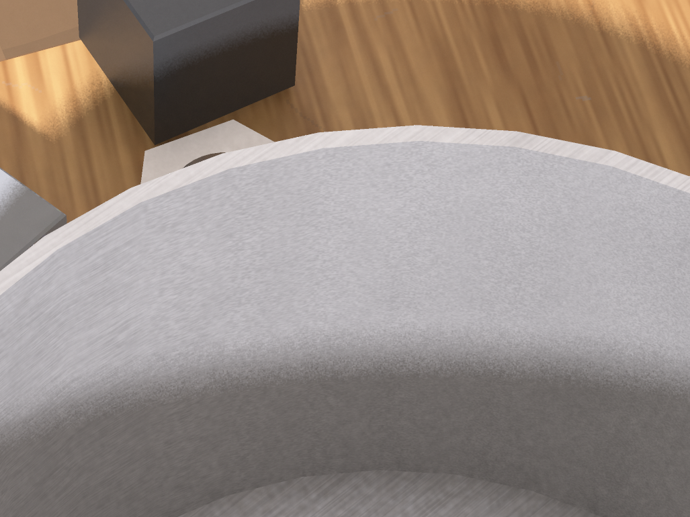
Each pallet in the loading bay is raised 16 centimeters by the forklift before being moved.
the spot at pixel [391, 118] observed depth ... 46.6 centimeters
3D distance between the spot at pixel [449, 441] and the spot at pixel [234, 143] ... 7.5 centimeters
